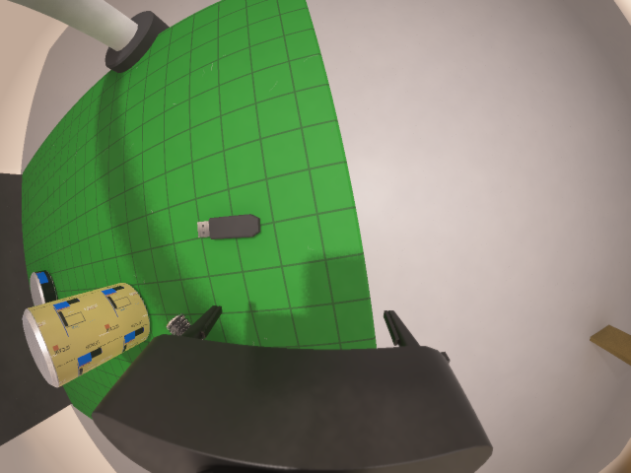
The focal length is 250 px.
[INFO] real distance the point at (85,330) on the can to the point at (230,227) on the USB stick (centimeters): 14.9
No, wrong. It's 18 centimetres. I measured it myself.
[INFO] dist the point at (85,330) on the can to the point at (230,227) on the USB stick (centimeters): 18
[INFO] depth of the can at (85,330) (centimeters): 15.1
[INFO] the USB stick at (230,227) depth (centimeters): 20.8
